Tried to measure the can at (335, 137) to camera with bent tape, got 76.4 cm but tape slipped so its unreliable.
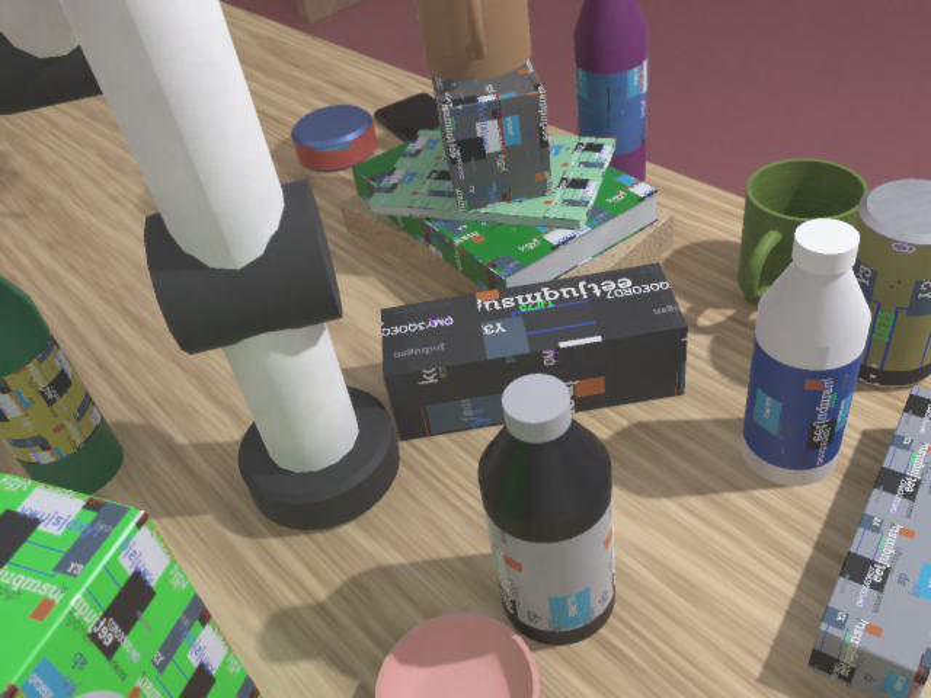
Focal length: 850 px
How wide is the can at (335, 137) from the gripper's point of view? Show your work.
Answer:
Distance from the camera ≈ 86.2 cm
Edges: (295, 148), (374, 128)
Size in pixels = √((374 - 295)² + (148 - 128)²) = 81 px
Physical size = distance from the camera × size in pixels / focal length = 86.2 × 81 / 850 = 8.2 cm
